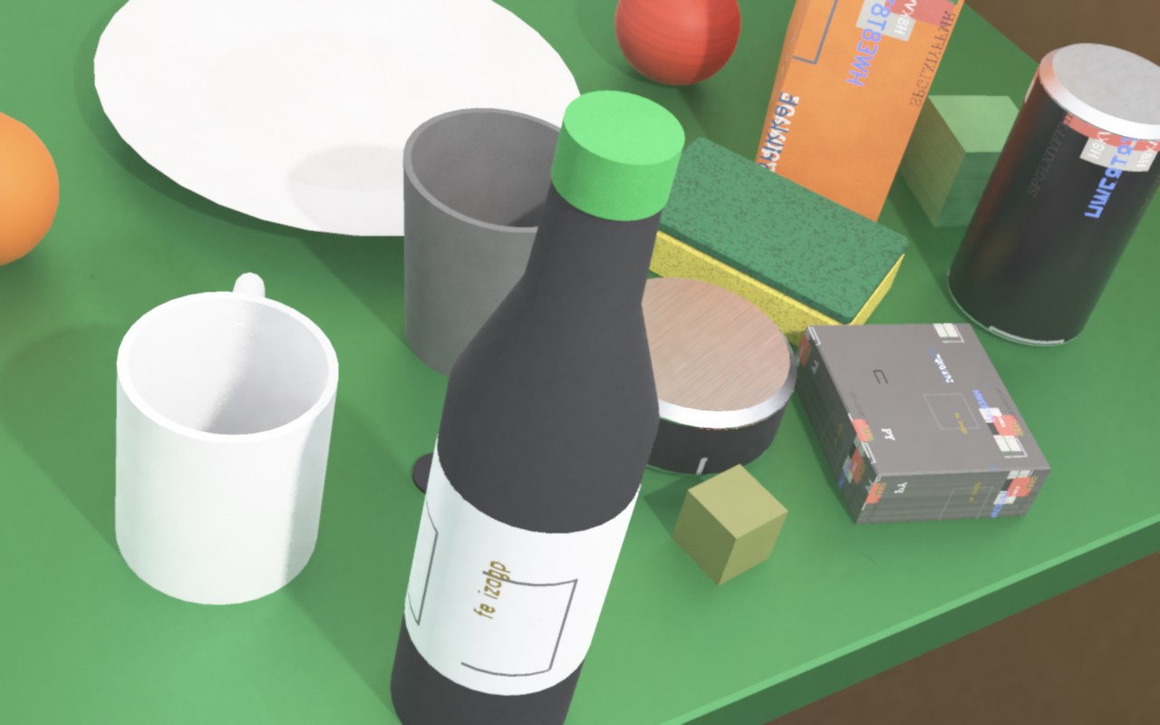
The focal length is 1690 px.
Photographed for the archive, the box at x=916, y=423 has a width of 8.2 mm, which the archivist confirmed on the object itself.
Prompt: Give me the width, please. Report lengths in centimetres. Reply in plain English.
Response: It looks closer to 8.2 centimetres, so I'd double-check that 8.2 mm.

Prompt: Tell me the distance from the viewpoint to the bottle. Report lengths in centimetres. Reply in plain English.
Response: About 44.6 centimetres.

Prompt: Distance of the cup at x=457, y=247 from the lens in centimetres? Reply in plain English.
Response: Roughly 61.6 centimetres.

